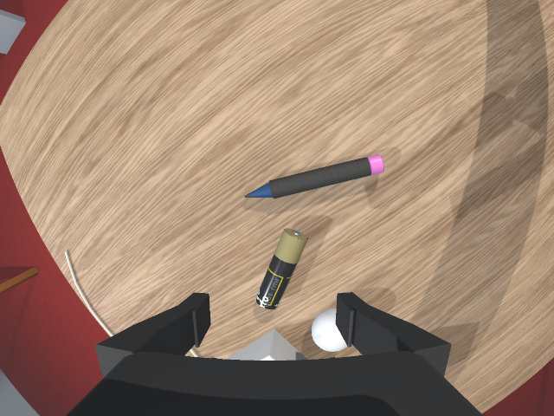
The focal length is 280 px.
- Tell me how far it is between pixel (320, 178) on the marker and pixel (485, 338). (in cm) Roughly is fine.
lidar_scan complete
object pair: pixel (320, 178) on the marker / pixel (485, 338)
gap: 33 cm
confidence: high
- 33 cm.
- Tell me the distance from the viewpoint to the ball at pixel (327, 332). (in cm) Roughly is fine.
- 25 cm.
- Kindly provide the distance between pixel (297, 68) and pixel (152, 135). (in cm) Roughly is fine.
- 17 cm.
